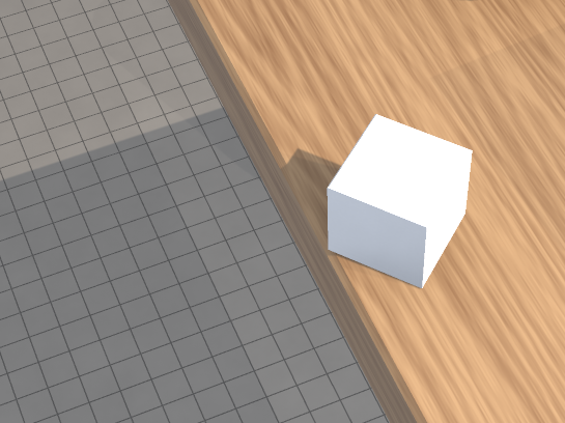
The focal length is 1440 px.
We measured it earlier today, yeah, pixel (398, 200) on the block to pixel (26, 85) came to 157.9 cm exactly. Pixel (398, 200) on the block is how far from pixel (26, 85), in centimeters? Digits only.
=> 157.9
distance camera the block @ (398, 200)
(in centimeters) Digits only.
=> 46.4
